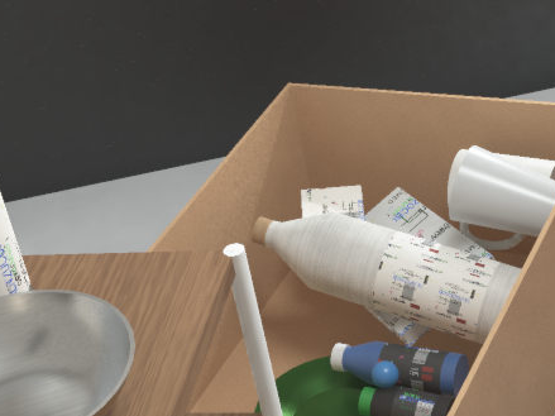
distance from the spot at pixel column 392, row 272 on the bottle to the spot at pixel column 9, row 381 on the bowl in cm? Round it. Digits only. 65
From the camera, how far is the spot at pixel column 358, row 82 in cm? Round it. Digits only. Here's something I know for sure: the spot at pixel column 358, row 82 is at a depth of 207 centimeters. 207
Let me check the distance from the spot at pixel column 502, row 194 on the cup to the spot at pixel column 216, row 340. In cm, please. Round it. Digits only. 38
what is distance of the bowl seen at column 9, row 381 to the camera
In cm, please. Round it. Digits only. 95
